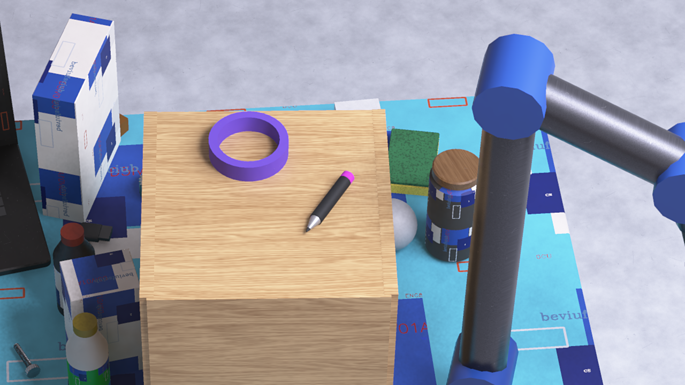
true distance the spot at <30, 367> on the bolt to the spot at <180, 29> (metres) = 1.46
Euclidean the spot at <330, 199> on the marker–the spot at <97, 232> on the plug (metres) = 0.49
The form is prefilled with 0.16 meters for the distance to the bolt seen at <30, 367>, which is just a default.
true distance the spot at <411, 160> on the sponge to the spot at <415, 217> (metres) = 0.13
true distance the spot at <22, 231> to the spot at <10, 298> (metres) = 0.11
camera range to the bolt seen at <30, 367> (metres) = 3.18
